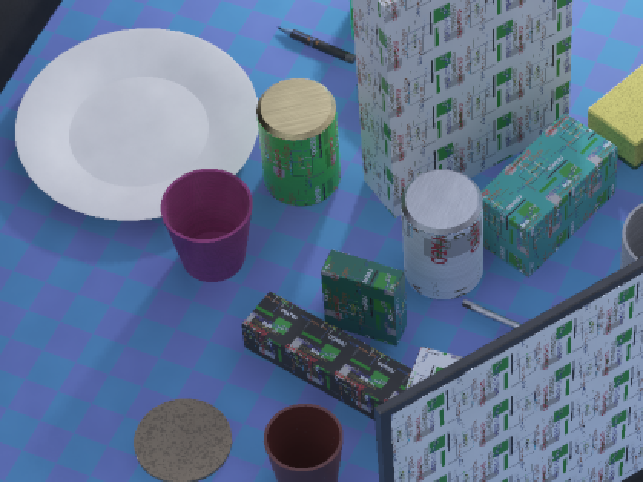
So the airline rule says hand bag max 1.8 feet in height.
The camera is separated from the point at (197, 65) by 9.1 feet.
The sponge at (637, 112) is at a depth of 8.8 feet.
